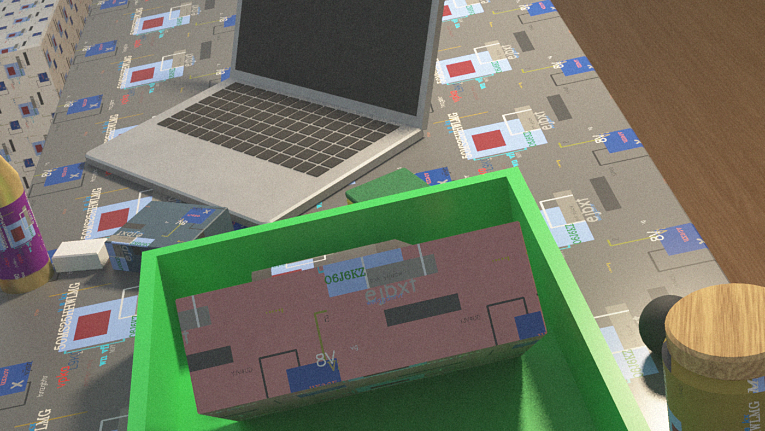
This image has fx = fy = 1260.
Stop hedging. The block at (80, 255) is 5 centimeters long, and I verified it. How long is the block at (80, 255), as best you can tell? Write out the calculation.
True span: about 5.0 cm (given)
Answer: 5.0 cm
